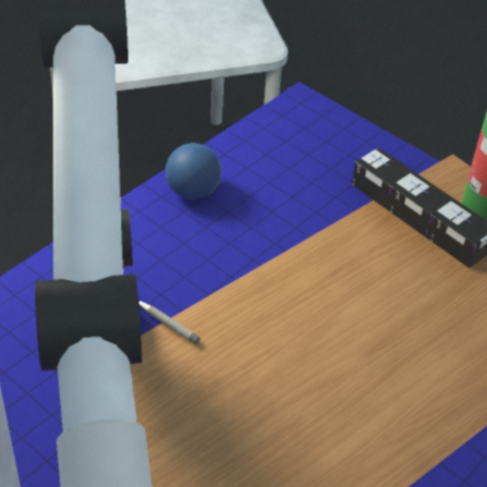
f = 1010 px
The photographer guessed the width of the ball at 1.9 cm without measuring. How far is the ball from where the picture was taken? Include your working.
True span ≈ 6.4 cm
Edges: (166, 171), (220, 171)
Apparent span = 220 - 166 = 54 px
Distance = focal length * true span / apparent span = 1010 * 6.4 / 54 = 119.7 cm
